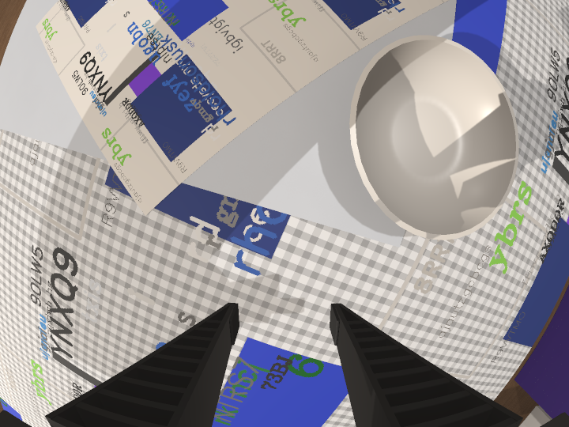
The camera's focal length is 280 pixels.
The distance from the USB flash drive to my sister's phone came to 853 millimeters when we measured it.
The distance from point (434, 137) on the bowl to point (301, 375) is 191 millimeters.
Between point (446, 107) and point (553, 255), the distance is 185 millimeters.
